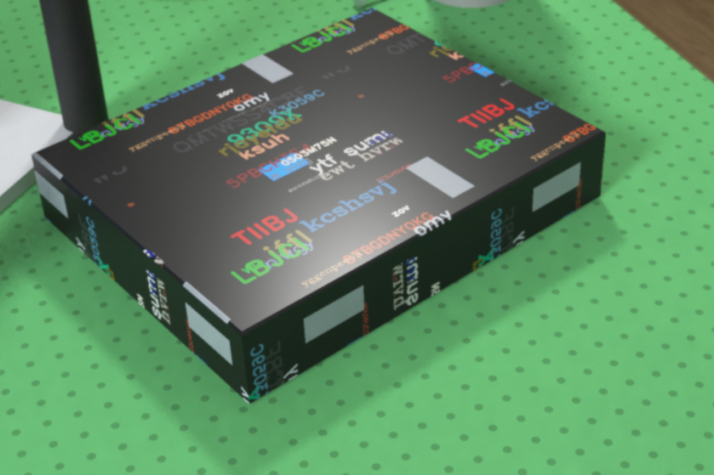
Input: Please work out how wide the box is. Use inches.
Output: around 5.9 in
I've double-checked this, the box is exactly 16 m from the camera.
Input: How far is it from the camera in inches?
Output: It looks closer to 16.3 in, so I'd double-check that 16 m.
